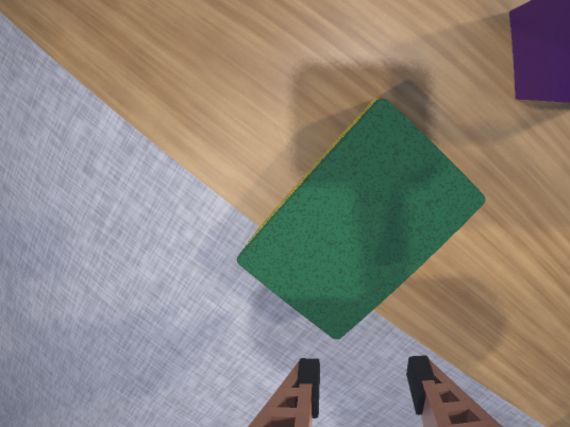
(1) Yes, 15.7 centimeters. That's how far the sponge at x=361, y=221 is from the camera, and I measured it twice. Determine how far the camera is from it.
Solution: 15.7 centimeters
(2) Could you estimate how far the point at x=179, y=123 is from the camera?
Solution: 19.9 centimeters
